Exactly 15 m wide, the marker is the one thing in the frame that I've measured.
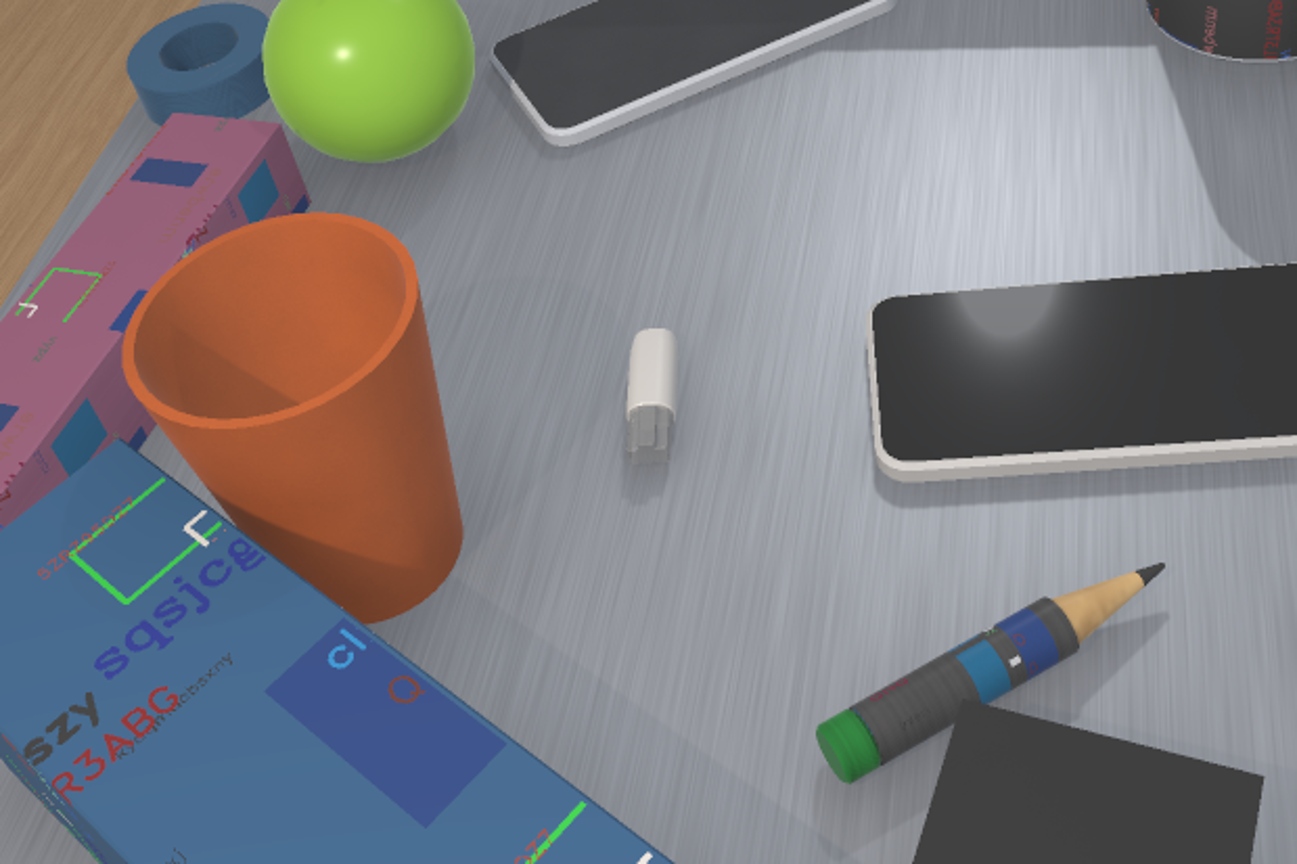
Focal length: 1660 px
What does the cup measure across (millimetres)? 67 mm
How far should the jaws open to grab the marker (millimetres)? It looks closer to 15 mm, so I'd double-check that 15 m.
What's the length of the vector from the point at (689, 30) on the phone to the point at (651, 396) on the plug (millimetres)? 188 mm
